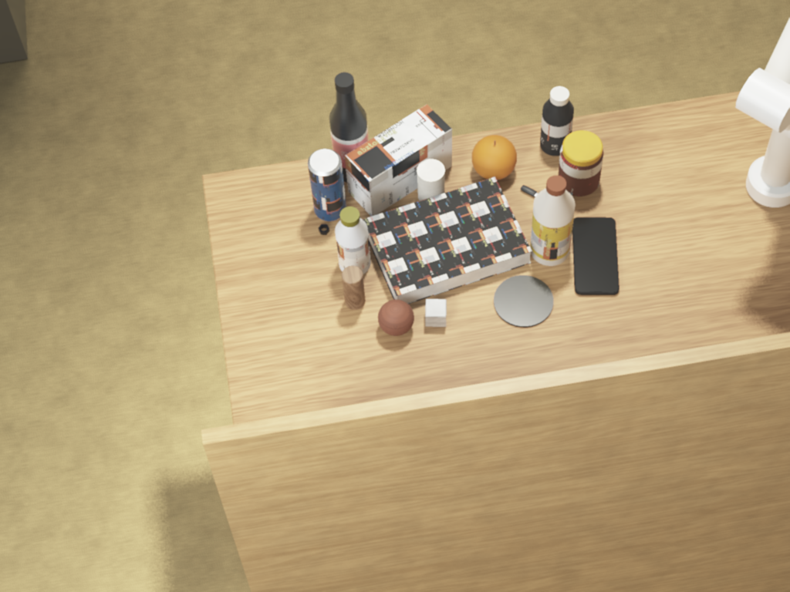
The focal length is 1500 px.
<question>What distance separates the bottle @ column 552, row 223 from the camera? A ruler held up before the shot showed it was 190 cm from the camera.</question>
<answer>190 cm</answer>
